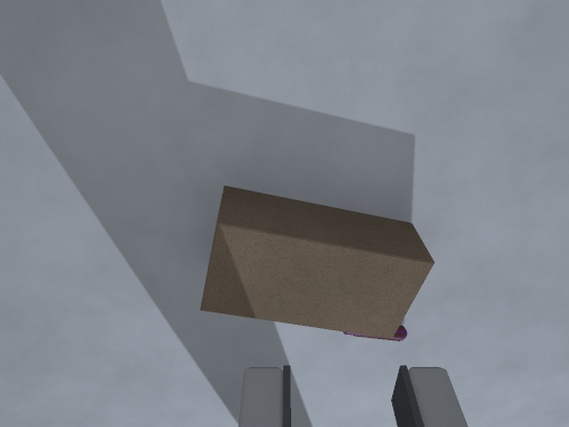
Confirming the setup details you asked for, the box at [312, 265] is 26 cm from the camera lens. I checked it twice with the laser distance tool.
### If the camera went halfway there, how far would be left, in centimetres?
That would be 13 cm.

